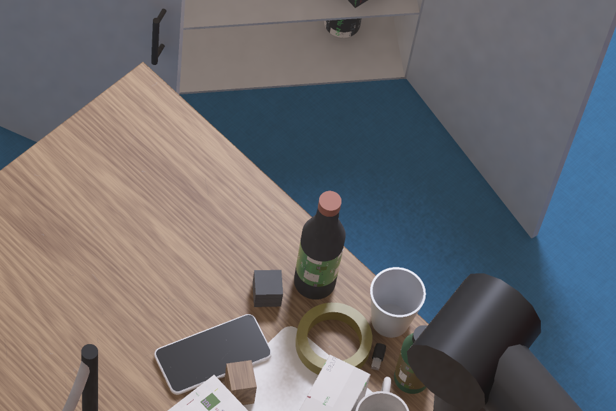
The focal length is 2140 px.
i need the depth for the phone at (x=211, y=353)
Roughly 3 m.
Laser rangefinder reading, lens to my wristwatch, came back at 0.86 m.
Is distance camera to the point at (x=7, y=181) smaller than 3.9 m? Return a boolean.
True
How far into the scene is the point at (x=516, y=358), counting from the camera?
Roughly 2.4 m.
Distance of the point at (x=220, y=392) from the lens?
Roughly 2.9 m.
